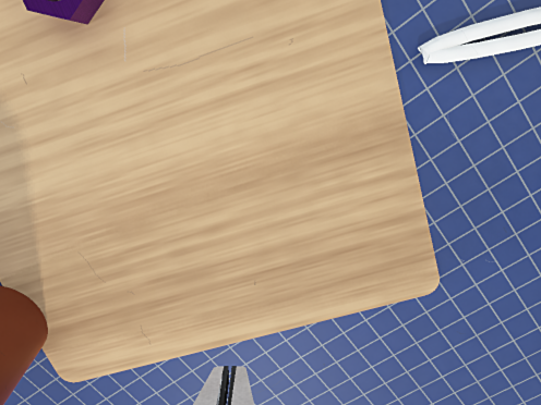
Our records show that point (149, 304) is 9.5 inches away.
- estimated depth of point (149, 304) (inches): 9.5
